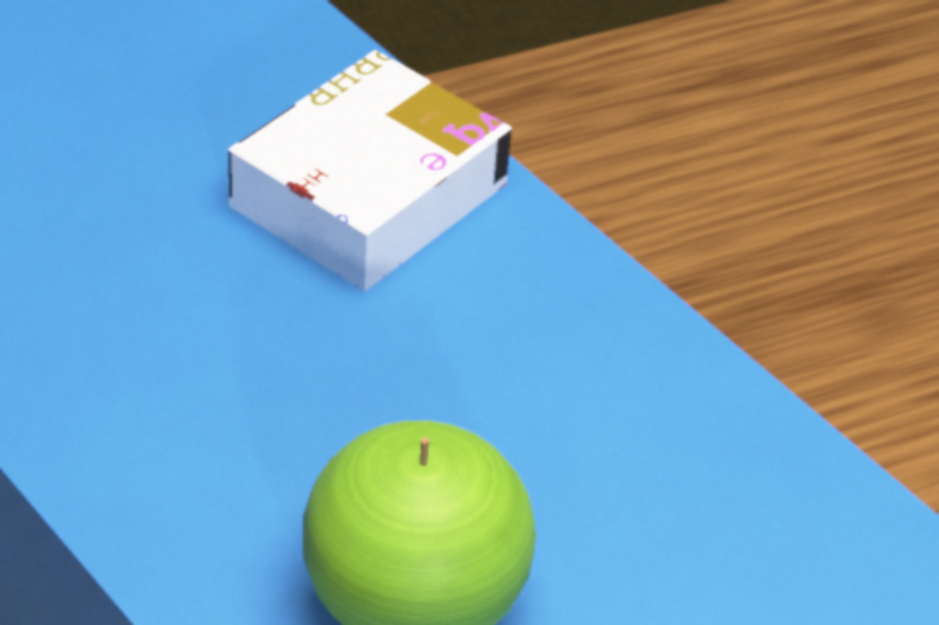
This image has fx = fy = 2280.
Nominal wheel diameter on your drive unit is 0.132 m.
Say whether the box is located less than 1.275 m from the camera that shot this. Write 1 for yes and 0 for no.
1
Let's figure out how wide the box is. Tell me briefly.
The span of the box from edge to edge is 0.088 m.
